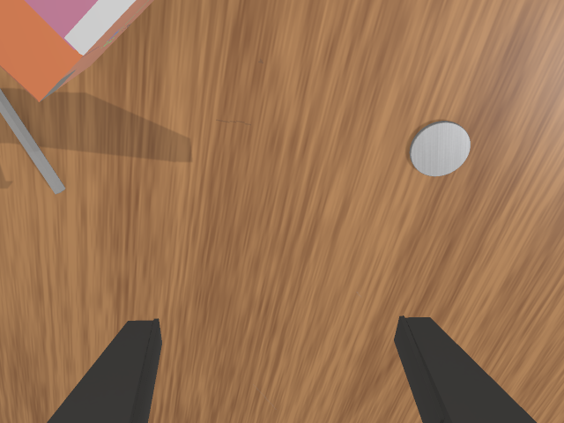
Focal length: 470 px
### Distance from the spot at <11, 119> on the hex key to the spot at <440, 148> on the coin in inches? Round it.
6

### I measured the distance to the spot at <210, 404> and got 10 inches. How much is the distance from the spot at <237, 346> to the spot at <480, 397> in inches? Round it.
6

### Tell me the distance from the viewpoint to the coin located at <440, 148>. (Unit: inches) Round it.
7

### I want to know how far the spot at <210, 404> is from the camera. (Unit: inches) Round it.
10

